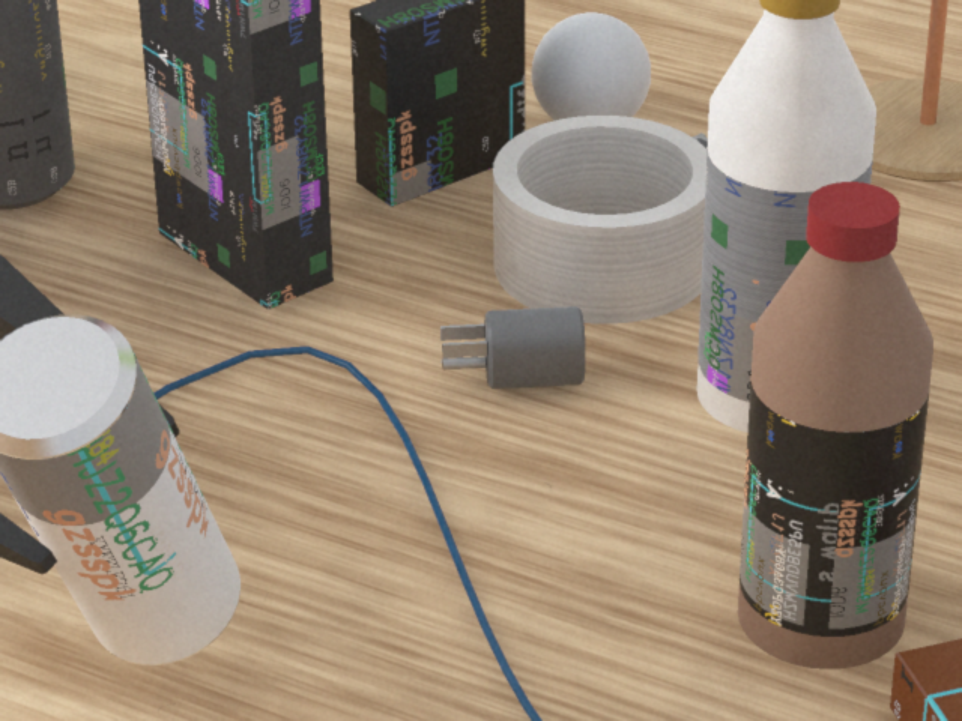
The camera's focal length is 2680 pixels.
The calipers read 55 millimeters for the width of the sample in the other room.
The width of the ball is 56 millimeters.
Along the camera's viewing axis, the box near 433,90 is 1206 millimeters out.
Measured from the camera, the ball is 1241 millimeters away.
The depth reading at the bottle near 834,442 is 900 millimeters.
